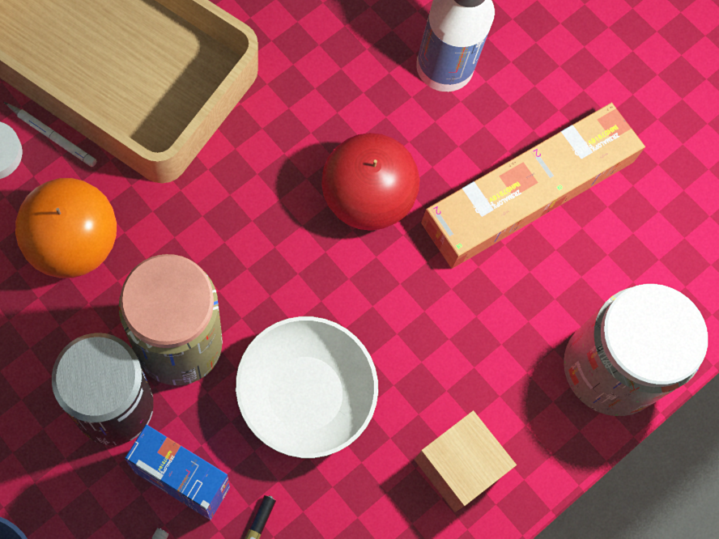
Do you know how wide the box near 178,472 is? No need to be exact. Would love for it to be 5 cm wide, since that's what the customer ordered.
approximately 3 cm
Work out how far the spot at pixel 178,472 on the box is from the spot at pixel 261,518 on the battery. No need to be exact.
approximately 10 cm
